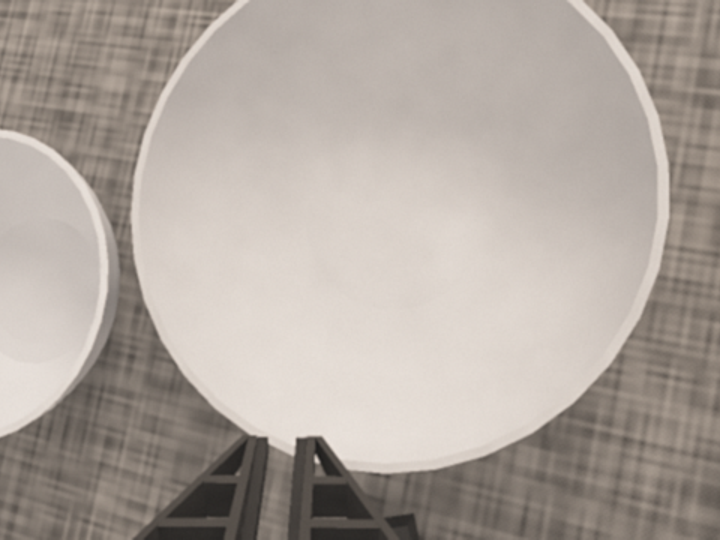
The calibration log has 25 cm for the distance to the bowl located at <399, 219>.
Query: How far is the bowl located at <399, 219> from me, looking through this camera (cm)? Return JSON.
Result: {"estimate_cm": 25}
